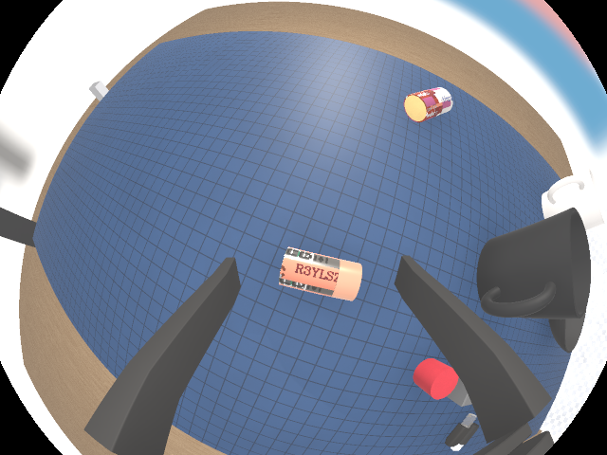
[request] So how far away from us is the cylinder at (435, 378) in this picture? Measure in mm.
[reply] 97 millimetres.
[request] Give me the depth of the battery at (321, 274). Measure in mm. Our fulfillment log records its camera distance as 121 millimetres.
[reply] 121 millimetres.
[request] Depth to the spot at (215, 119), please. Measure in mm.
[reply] 186 millimetres.
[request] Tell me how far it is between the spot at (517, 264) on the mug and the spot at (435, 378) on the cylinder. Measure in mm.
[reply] 105 millimetres.
